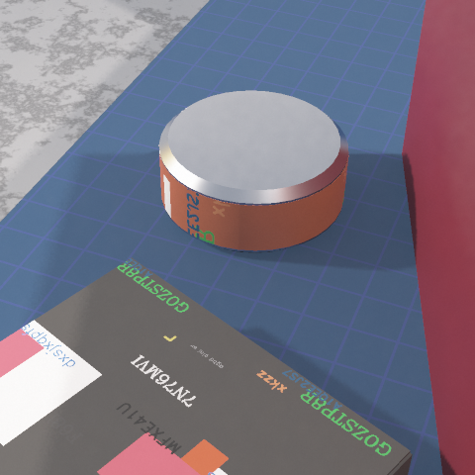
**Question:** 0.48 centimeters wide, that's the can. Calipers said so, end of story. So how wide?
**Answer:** 0.48 centimeters can't be right. It looks like about 8.1 centimeters.

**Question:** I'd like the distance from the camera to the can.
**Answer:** About 40.3 centimeters.

